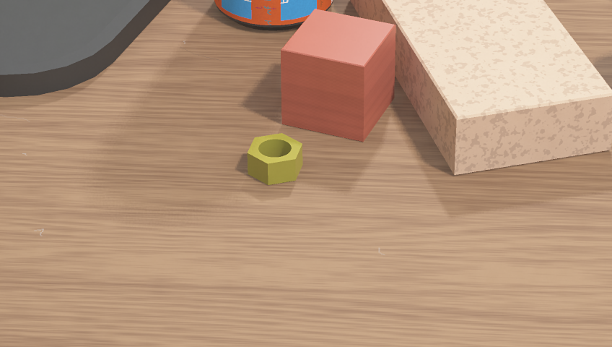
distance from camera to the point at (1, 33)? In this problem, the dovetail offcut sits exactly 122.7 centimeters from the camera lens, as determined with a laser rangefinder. About 86 centimeters from the camera.
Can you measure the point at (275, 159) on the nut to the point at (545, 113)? I get 10.6 centimeters.
